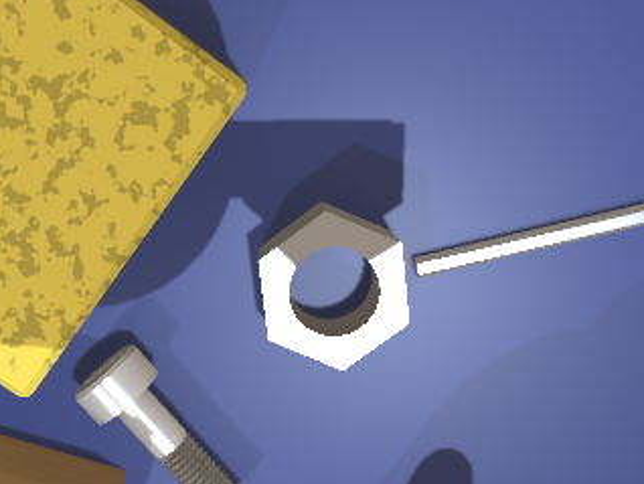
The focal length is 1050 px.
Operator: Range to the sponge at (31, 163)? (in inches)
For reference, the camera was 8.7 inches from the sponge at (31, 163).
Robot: 8.7 inches
